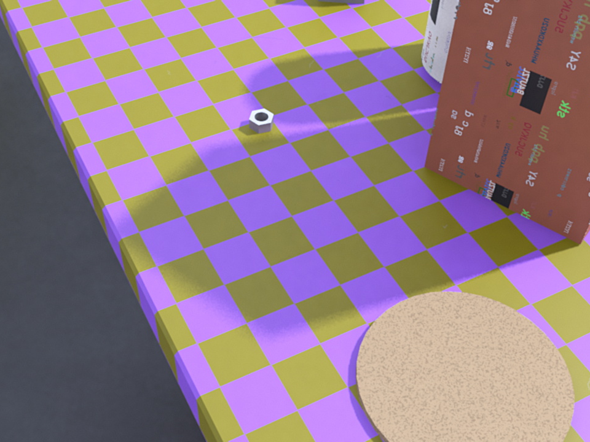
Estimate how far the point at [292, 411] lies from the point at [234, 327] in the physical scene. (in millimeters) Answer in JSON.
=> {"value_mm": 51}
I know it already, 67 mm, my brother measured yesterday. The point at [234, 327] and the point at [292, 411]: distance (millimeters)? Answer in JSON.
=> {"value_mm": 67}
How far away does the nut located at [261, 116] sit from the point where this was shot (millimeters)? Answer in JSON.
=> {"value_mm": 620}
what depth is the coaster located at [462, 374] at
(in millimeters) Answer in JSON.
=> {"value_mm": 472}
